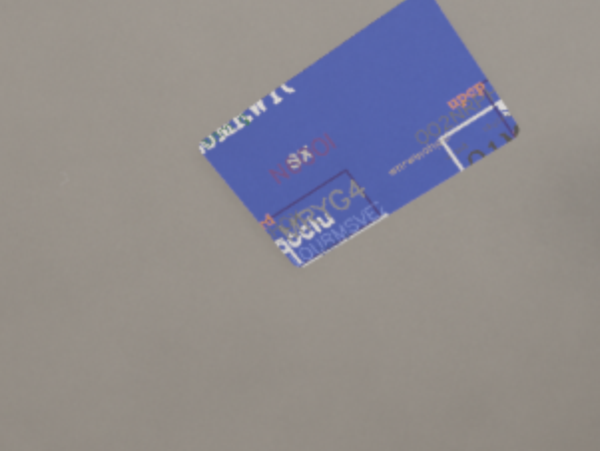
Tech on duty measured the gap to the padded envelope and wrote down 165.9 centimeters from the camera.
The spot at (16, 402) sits 32.4 centimeters from the camera.
